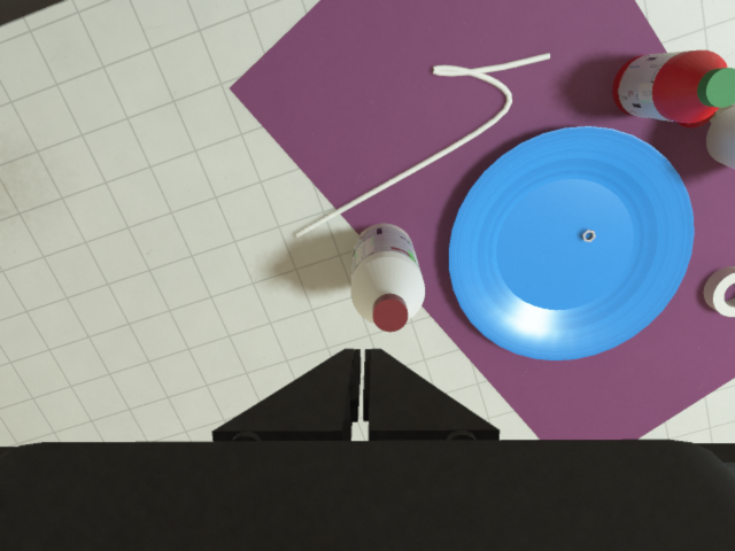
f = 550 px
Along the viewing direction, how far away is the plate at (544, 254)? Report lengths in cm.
Its depth is about 62.7 cm.
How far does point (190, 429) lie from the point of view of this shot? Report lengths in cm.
Depth: 70.8 cm.
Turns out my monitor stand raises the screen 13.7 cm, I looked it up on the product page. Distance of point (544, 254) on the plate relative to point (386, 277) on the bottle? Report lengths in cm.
That's roughly 23.4 cm.
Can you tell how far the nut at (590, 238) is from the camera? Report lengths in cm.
Roughly 61.6 cm from the viewpoint.
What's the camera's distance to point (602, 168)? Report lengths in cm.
58.9 cm, roughly.
